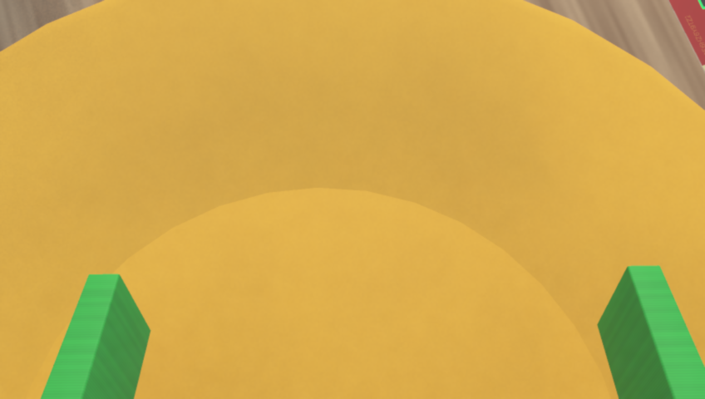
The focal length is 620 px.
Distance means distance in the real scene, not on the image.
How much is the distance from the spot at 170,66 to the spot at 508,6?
Just about 8.8 centimetres.

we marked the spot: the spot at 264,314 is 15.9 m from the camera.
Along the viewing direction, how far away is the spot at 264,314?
It looks closer to 15.9 centimetres, so I'd double-check that 15.9 m.

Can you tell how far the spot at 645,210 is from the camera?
15.7 centimetres from the camera.

